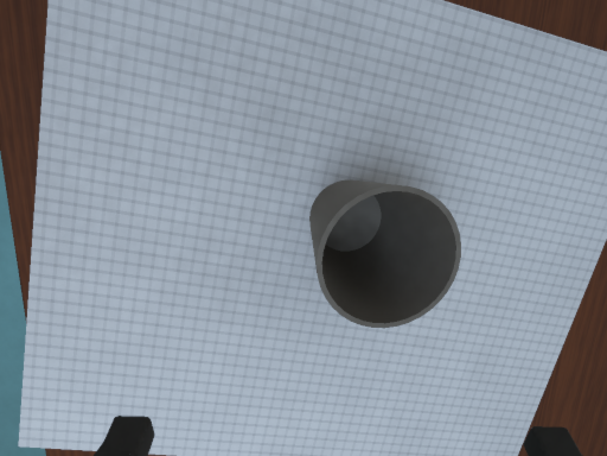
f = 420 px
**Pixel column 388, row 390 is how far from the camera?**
Measured from the camera, pixel column 388, row 390 is 36.3 cm away.

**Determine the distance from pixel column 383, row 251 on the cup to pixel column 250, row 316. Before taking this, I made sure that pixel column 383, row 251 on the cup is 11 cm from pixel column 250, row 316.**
The straight-line distance between pixel column 383, row 251 on the cup and pixel column 250, row 316 is 11 cm.

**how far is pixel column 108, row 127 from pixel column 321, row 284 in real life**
Between pixel column 321, row 284 and pixel column 108, row 127, the distance is 16.8 cm.

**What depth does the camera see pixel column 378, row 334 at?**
Seen from the camera, pixel column 378, row 334 lies at a depth of 33.3 cm.

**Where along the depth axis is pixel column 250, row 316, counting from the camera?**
The z-distance from the camera to pixel column 250, row 316 is 31.1 cm.

